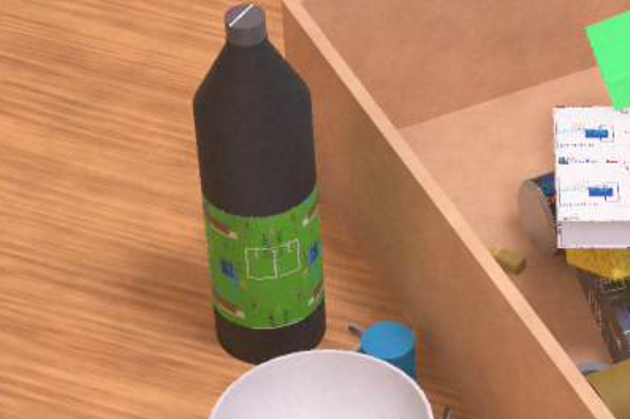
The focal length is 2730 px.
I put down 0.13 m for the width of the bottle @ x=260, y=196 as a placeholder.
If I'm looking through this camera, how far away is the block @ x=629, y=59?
2.21 m

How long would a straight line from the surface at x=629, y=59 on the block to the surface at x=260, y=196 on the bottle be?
0.35 m

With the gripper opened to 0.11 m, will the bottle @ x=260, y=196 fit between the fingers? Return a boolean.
true

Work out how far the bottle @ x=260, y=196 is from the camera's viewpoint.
2.03 m

